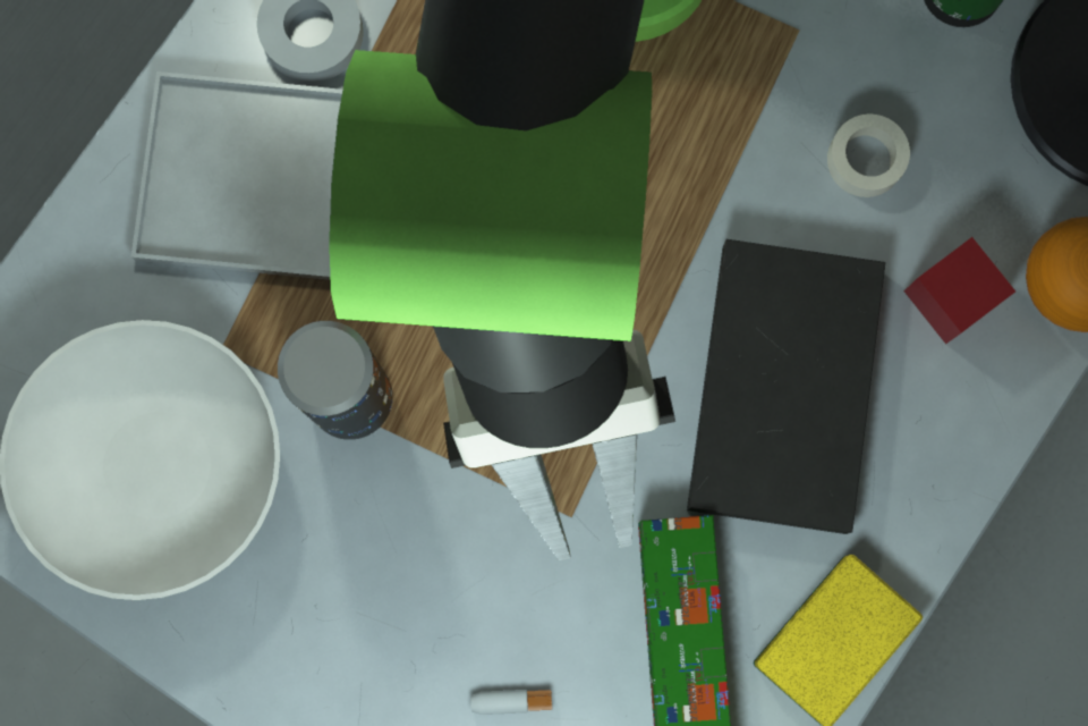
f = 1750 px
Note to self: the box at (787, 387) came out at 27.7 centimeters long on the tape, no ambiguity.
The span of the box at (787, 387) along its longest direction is 27.7 centimeters.
